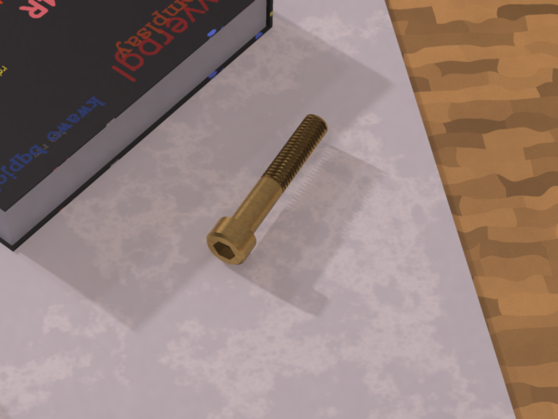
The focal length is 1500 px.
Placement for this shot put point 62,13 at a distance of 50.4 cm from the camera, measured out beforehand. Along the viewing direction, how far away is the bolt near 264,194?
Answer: approx. 47.1 cm
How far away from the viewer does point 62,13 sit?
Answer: 50.4 cm
